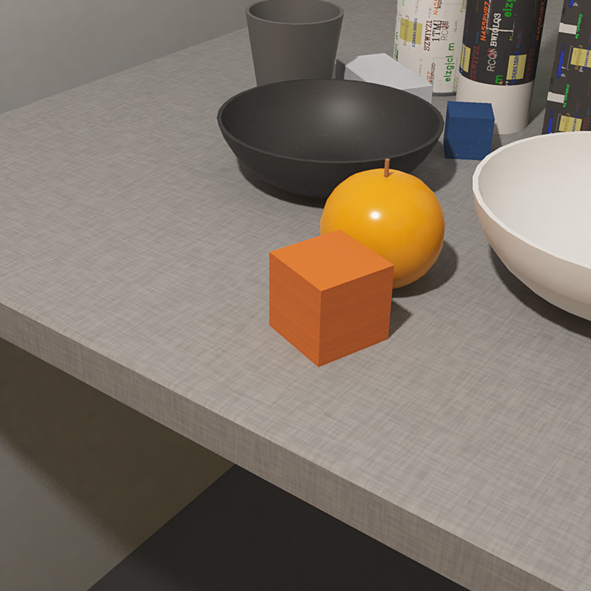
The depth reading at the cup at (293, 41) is 71 cm.
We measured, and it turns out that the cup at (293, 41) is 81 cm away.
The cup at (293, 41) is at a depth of 81 cm.
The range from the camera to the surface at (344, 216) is 57 cm.
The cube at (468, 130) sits 78 cm from the camera.
